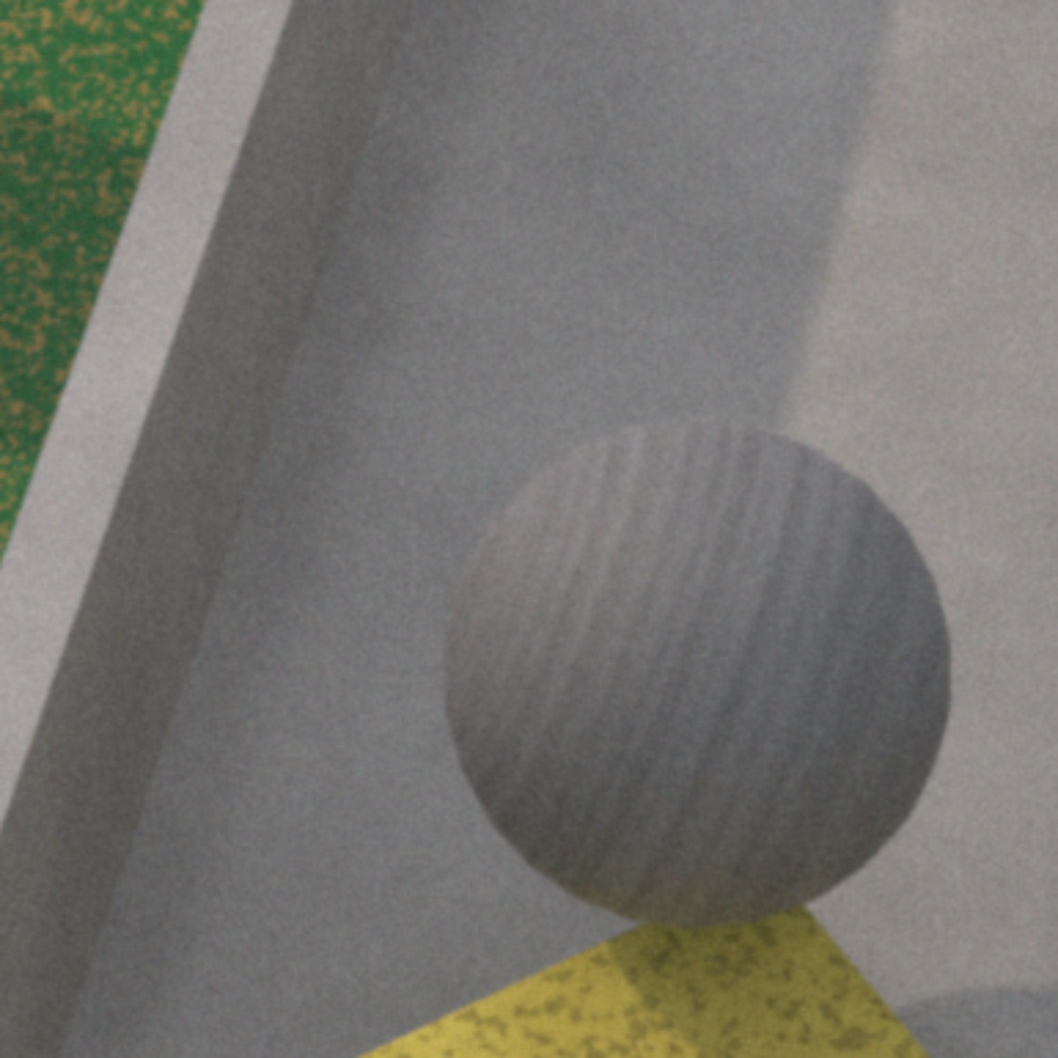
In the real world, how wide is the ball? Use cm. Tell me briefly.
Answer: The width across the ball works out to 7.1 cm.
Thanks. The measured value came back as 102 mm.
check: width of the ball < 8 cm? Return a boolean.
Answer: false
